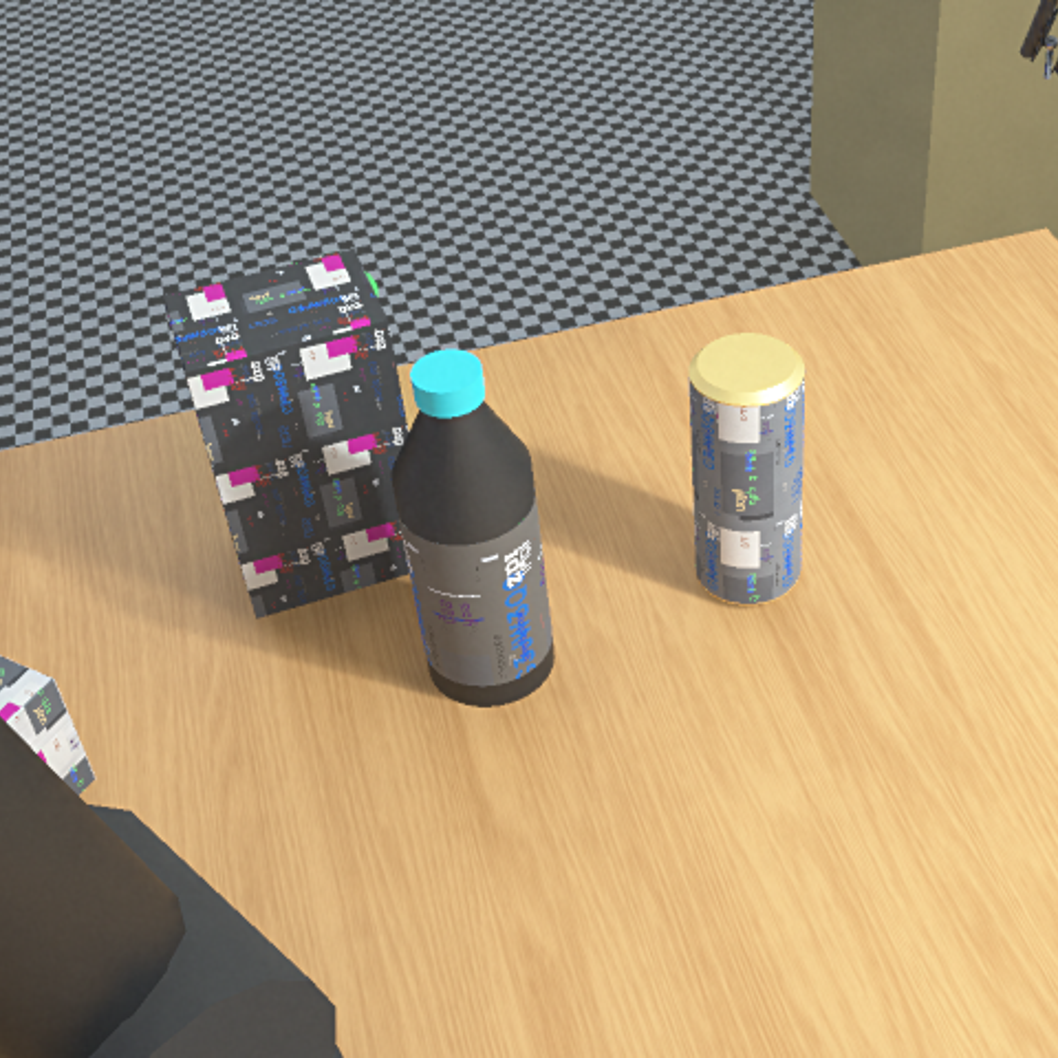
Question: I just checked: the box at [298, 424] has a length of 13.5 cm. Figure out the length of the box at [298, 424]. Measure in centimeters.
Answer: 13.5 centimetres

